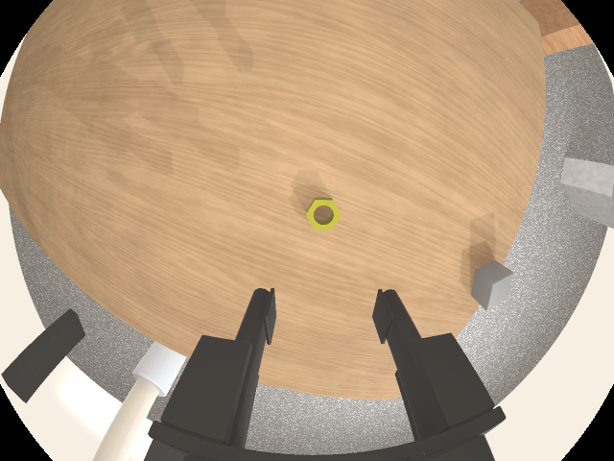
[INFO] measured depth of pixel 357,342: 23.7 centimeters.
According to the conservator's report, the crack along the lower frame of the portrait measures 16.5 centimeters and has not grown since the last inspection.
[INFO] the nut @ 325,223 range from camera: 18.2 centimeters.
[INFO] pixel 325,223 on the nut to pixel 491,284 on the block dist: 20.4 centimeters.
